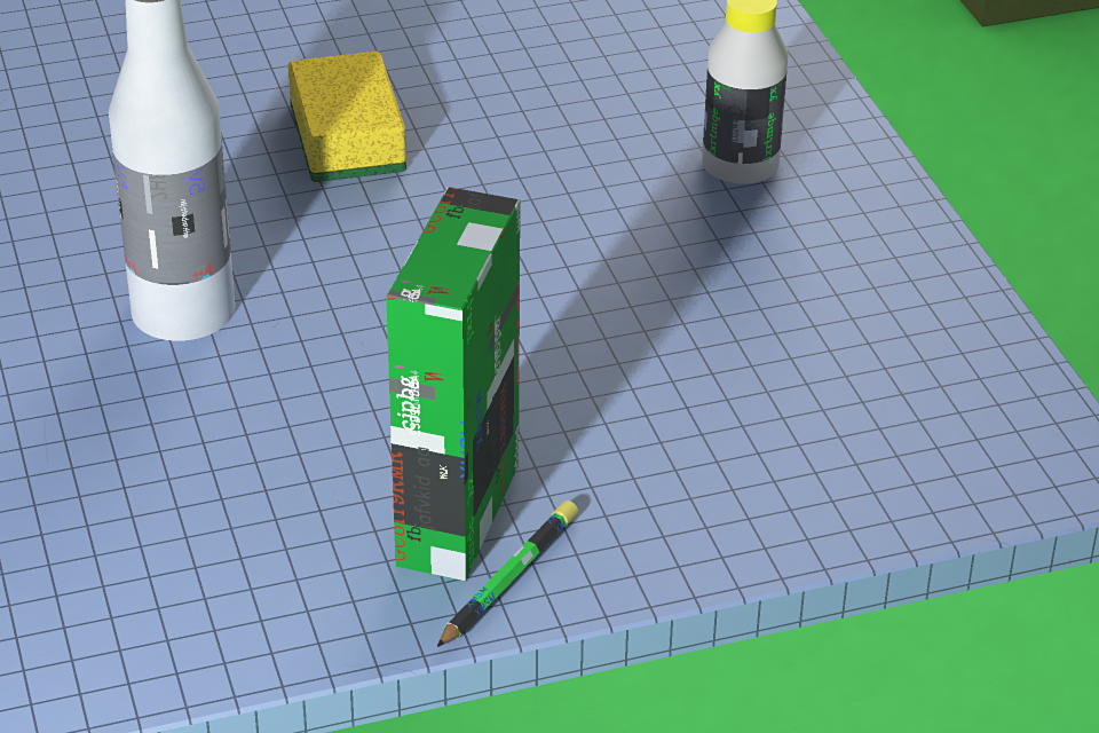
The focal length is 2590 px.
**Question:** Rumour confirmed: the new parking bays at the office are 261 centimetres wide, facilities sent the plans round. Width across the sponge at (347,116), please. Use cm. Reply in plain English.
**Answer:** The span of the sponge at (347,116) from edge to edge is 6 centimetres.

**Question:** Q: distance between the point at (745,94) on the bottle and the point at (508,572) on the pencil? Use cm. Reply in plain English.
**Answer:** The straight-line distance between the point at (745,94) on the bottle and the point at (508,572) on the pencil is 39 centimetres.

